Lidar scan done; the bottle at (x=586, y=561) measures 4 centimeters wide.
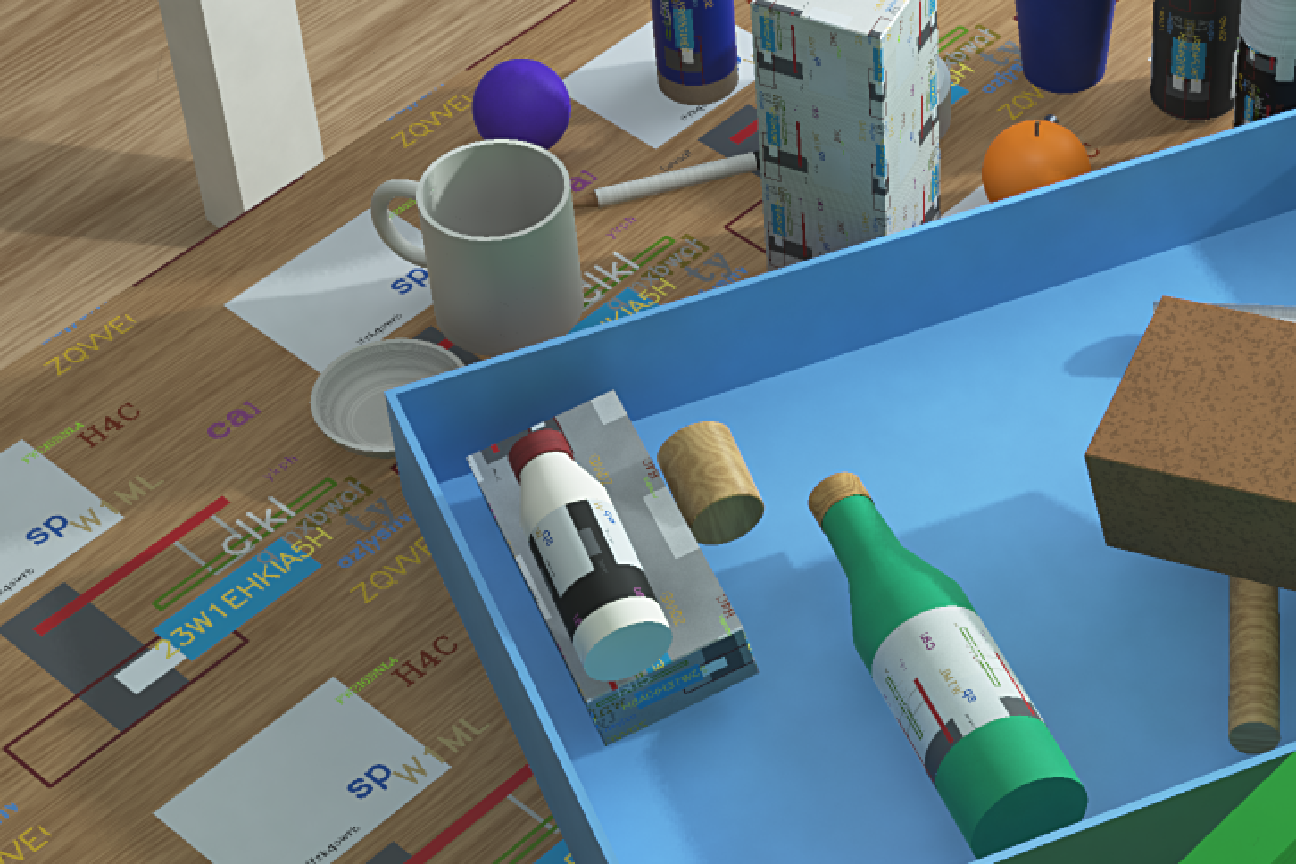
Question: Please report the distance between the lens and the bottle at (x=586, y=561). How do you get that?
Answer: True size ≈ 4.0 cm, as given
Endpoints: (542, 573), (626, 534)
Apparent size = sqrt((626 - 542)^2 + (573 - 534)^2) = 93 px
Focal length ≈ 3330 px
Distance from the camera = focal length * true size / apparent size = 3330 * 4.0 / 93 = 143.2 cm
